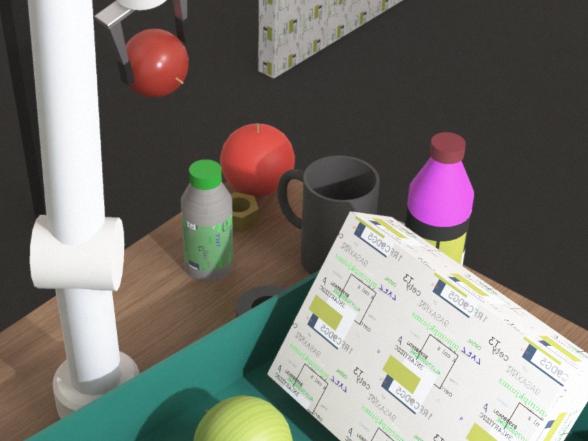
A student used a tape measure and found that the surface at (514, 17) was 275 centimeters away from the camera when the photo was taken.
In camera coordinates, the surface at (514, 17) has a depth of 275 centimeters.
